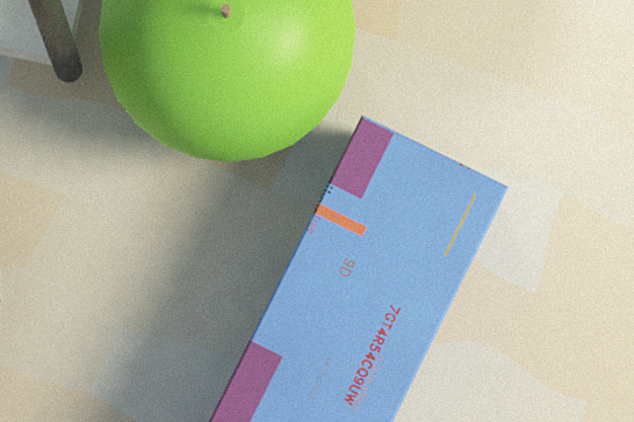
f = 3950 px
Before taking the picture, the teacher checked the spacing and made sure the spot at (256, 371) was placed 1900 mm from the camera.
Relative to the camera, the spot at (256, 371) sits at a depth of 1900 mm.
